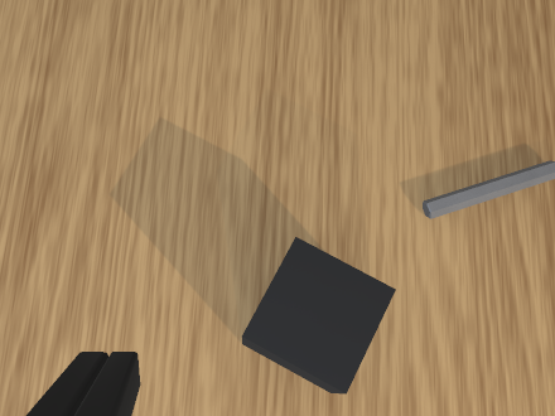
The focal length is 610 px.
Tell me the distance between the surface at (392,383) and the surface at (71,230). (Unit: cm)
Approx. 17.1 cm

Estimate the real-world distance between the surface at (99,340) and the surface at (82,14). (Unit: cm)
Approx. 17.6 cm

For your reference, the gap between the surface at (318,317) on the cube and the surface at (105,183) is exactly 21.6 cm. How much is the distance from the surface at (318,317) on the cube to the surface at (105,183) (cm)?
21.6 cm

